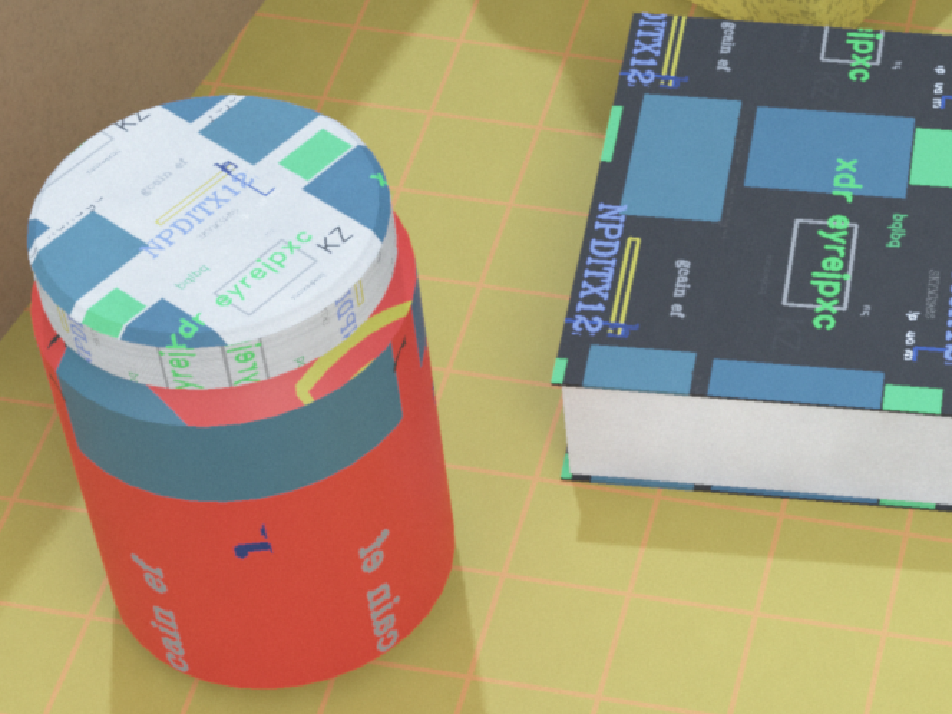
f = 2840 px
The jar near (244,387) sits 529 mm from the camera.
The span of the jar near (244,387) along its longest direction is 123 mm.
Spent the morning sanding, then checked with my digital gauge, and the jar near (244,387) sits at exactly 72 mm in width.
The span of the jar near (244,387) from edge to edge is 72 mm.
